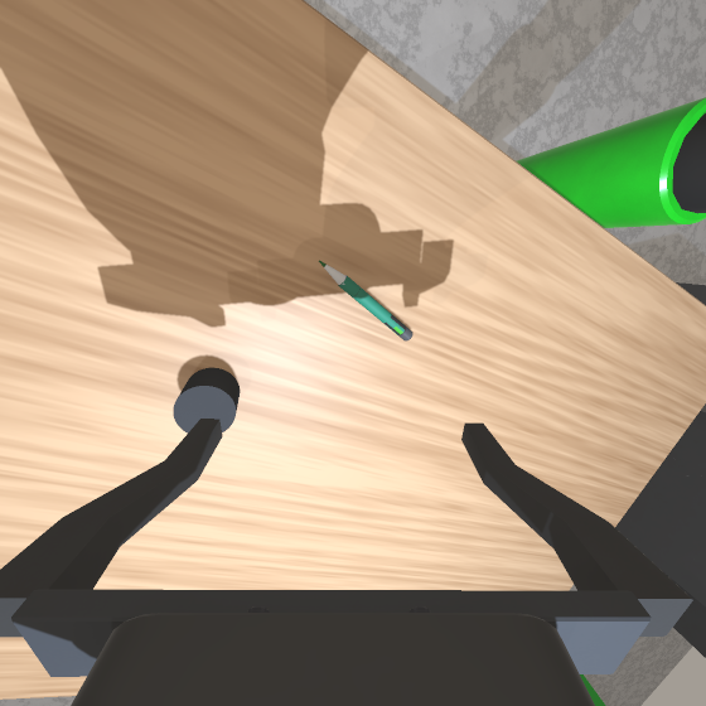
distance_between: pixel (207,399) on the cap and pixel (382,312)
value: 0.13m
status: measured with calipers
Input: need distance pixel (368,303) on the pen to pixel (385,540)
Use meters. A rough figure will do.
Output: 0.24m
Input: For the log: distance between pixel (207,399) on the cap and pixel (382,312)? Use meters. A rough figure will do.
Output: 0.13m
